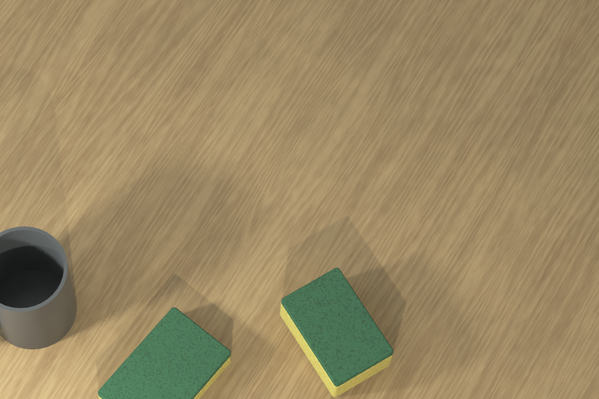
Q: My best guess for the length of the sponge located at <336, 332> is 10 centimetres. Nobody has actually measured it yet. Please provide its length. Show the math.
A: Distance from the camera ≈ 148.7 cm
Endpoints: (305, 284), (366, 378)
Span in pixels = √((366 − 305)² + (378 − 284)²) = 112 px
Focal length ≈ 1810 px
Real span = distance from the camera × span in pixels / focal length = 148.7 × 112 / 1810 = 9.2 cm
